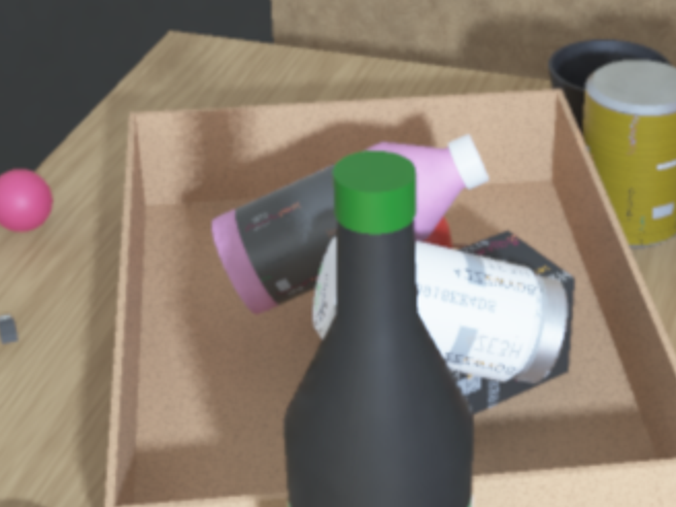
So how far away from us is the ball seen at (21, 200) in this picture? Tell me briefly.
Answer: That's 106.5 cm.
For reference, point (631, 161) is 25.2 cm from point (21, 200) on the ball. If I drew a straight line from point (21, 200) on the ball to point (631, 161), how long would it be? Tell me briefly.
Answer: That's given as 25.2 cm.
